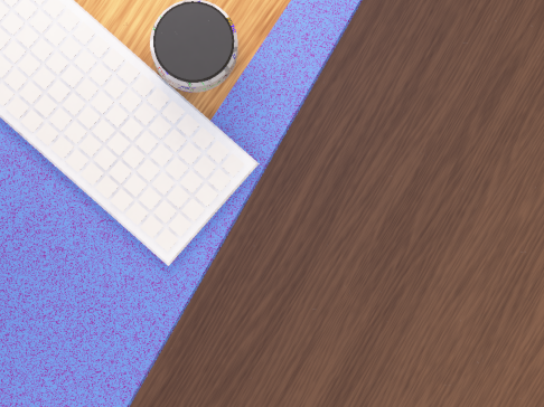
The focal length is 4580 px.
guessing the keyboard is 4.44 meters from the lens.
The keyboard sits 4.37 meters from the camera.
